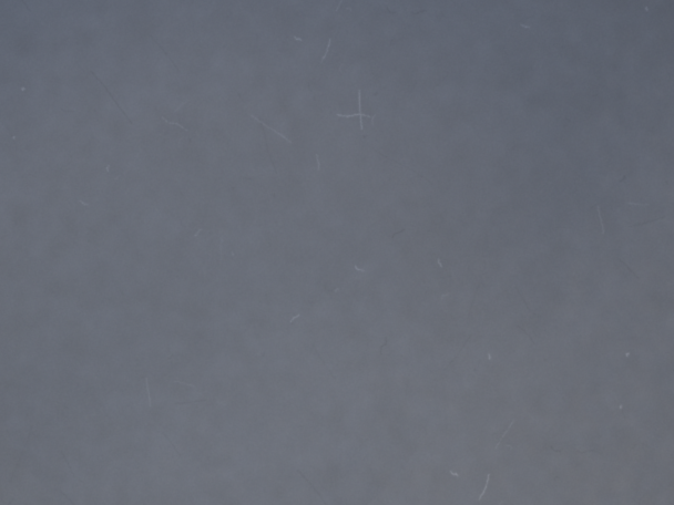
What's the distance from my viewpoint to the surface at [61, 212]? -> About 0.317 m from the camera.
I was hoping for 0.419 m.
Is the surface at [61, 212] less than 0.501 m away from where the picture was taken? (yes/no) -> Yes.
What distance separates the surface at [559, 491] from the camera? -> Its depth is about 0.293 m.
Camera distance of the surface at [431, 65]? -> Roughly 0.314 m.
